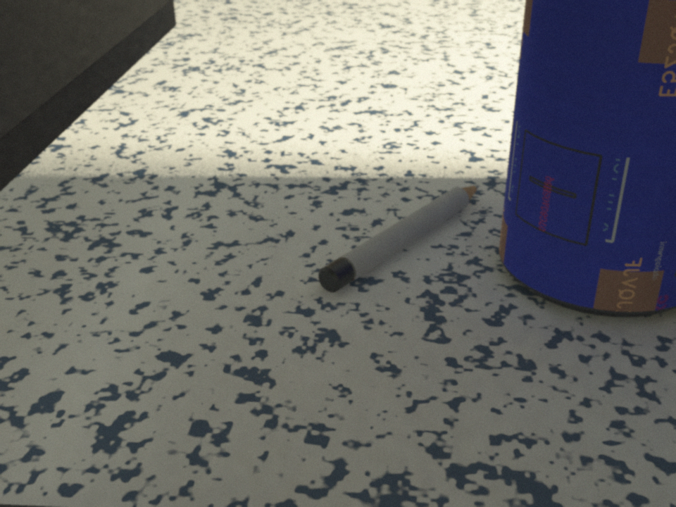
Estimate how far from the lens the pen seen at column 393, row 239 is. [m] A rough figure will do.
~0.3 meters

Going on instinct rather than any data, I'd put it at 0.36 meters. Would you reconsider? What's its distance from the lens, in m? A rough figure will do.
~0.3 meters

